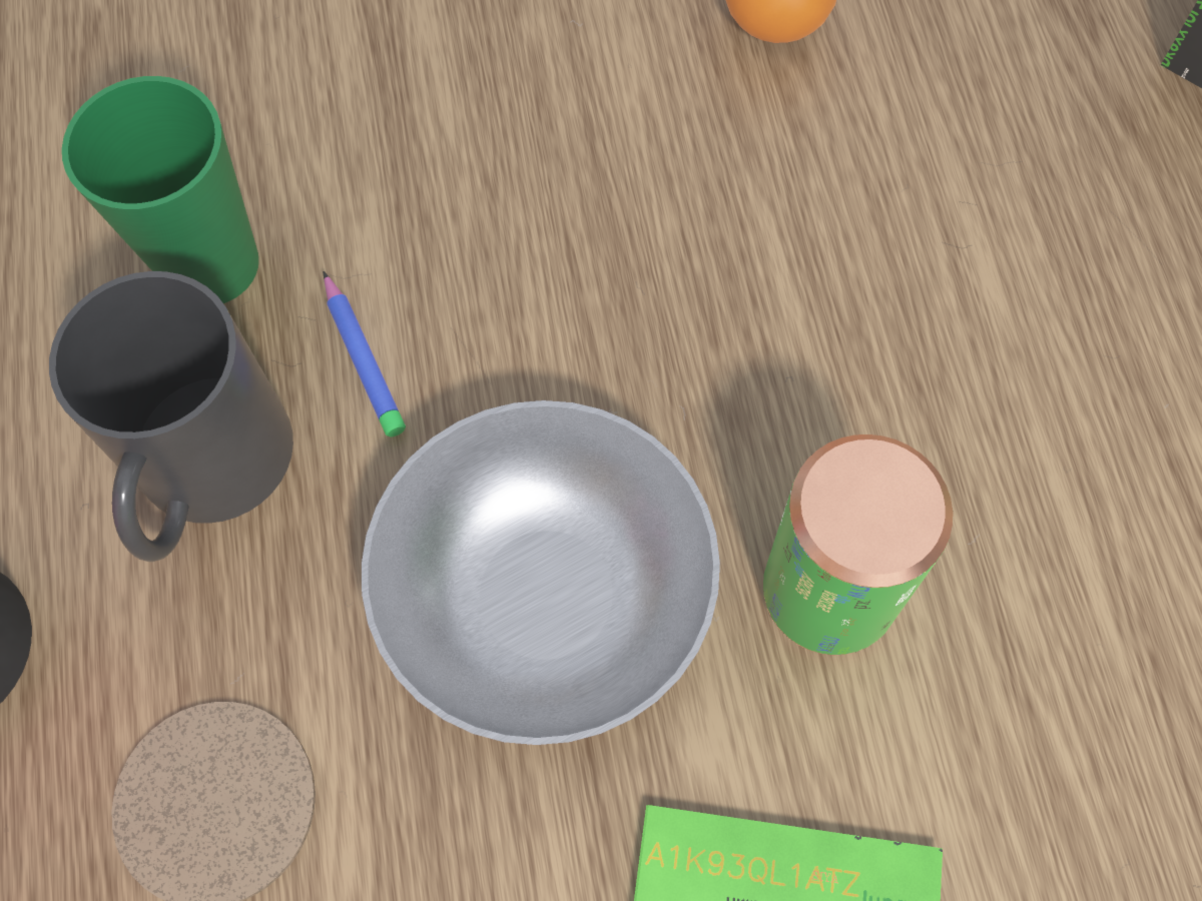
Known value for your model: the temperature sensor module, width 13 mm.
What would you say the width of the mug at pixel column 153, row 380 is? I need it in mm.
78 mm
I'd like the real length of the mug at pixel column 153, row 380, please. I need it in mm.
130 mm
